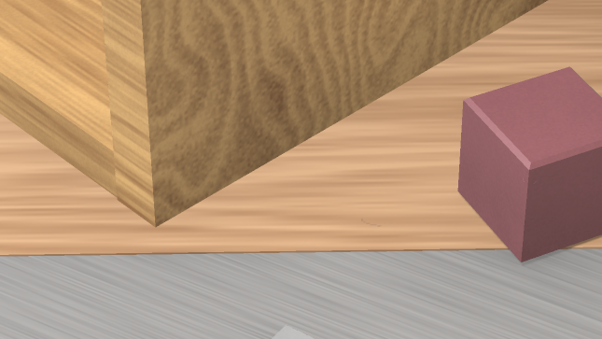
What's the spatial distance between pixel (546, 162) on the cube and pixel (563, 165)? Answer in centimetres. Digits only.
0.5
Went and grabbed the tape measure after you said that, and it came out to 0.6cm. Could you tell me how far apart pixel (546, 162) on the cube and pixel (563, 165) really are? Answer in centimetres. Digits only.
0.6
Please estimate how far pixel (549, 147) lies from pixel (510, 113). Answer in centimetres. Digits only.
1.8
